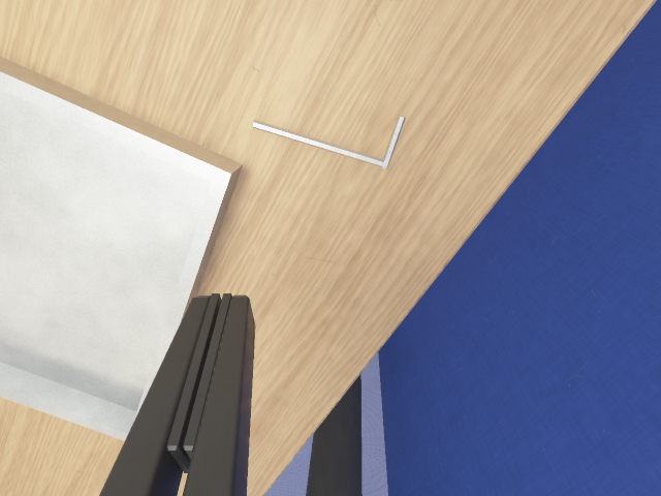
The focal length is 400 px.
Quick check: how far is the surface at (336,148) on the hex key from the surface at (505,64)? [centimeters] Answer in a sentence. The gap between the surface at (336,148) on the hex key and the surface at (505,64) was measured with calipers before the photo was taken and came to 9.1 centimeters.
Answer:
It comes to 9.1 cm.
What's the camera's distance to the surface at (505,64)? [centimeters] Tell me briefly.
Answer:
19.4 cm.
